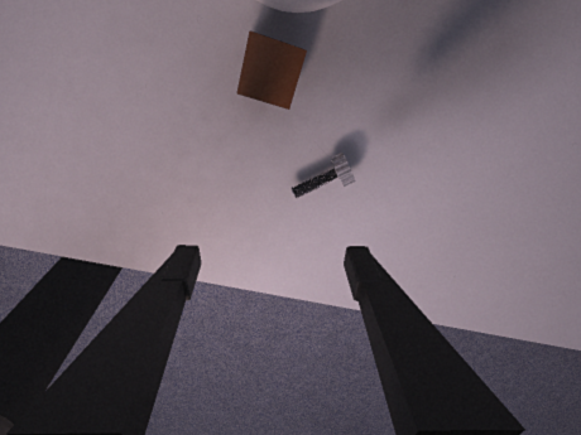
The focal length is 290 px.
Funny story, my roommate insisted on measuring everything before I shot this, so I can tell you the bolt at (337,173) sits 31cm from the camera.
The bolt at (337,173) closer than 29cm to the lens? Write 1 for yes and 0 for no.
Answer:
0
